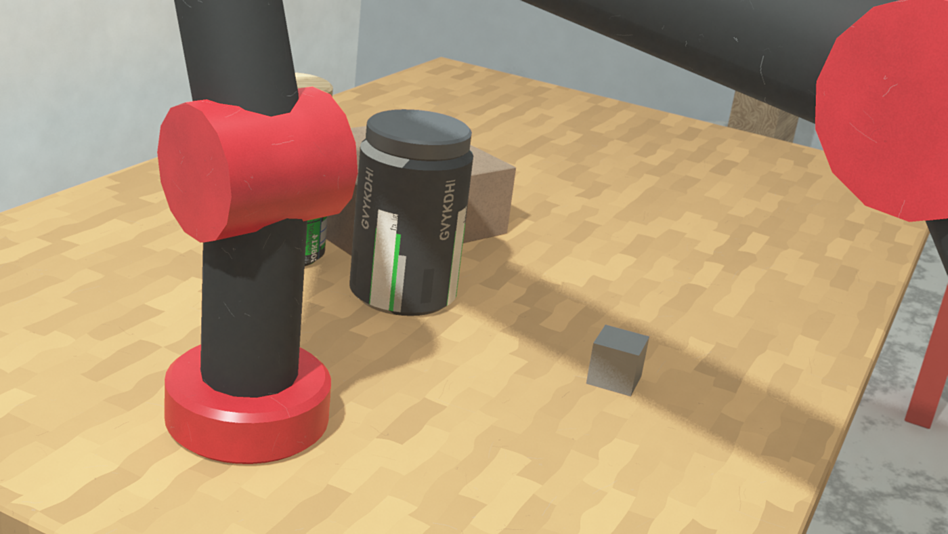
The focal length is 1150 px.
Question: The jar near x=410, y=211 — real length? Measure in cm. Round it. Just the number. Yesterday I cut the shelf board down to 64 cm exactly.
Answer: 15

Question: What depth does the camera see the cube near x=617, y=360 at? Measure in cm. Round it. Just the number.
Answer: 79

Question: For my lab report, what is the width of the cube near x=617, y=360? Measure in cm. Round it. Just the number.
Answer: 4

